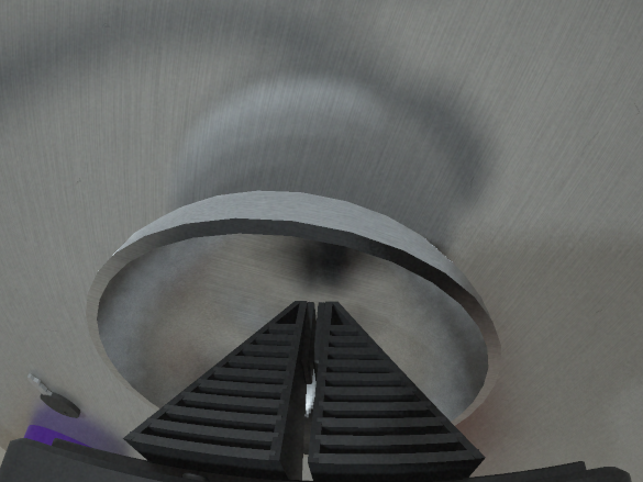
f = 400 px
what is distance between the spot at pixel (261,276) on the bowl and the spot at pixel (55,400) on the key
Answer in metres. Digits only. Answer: 0.196
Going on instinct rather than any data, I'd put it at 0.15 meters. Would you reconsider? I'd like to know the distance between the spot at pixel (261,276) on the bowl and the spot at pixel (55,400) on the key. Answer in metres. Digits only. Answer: 0.196
